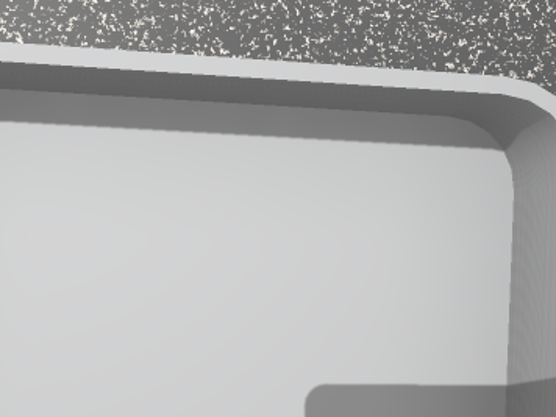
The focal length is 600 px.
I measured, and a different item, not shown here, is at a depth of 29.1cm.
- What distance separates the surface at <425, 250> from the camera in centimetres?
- 17.7cm.
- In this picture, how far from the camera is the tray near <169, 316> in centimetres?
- 16.5cm.
